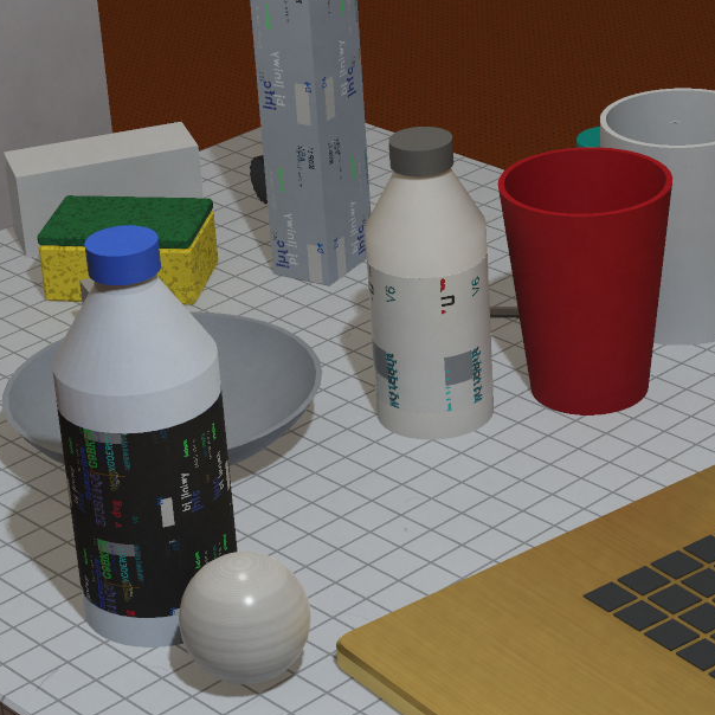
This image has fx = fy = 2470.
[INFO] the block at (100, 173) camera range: 141 centimeters
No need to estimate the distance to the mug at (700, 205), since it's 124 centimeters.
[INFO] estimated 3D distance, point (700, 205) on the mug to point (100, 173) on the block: 36 centimeters
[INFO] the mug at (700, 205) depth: 124 centimeters
